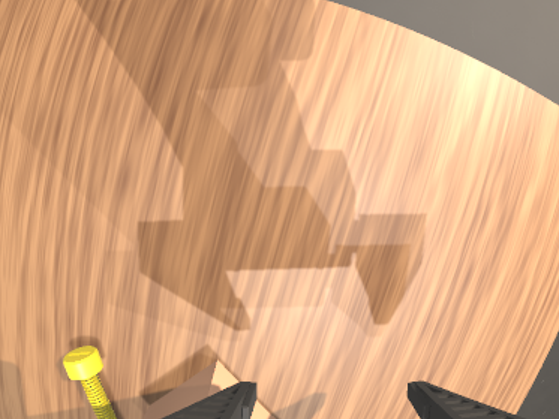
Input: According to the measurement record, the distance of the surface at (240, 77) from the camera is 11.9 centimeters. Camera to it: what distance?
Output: 11.9 centimeters
